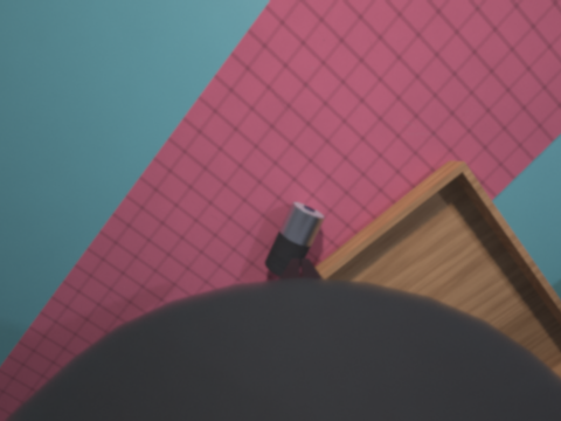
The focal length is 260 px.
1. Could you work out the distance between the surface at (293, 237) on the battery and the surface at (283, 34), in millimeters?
approximately 135 millimeters
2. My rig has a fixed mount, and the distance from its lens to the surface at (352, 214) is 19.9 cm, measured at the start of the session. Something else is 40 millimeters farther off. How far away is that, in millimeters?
239 millimeters
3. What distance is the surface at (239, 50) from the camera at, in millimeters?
approximately 179 millimeters
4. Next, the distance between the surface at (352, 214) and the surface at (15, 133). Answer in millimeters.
approximately 247 millimeters
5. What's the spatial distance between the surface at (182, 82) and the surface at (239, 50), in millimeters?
approximately 44 millimeters
